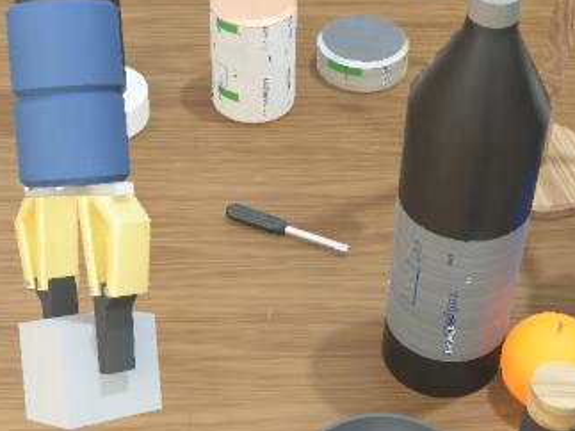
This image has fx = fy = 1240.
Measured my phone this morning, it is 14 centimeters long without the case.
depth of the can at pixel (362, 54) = 114 centimeters.
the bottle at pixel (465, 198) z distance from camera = 76 centimeters.
